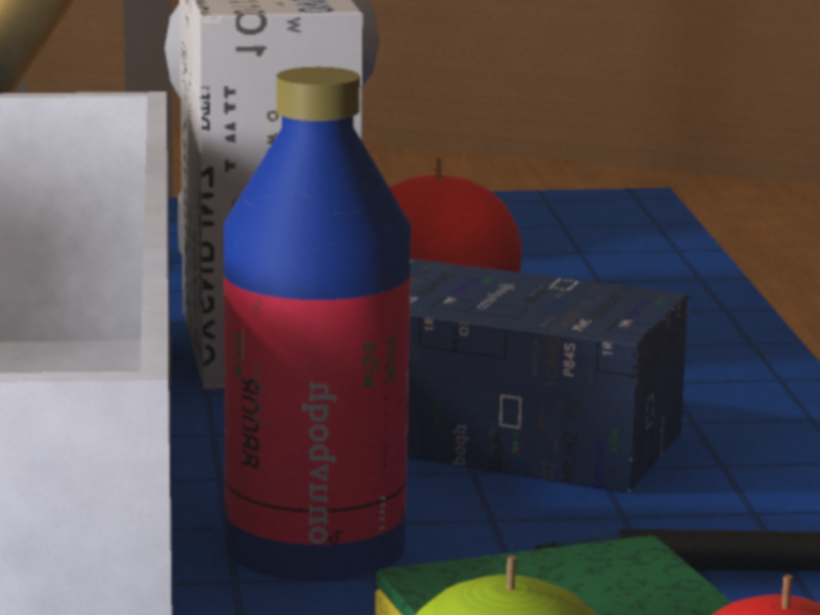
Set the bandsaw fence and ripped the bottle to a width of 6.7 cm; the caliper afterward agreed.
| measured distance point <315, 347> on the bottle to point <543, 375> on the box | 14.5 cm |
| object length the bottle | 18.7 cm |
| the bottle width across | 6.7 cm |
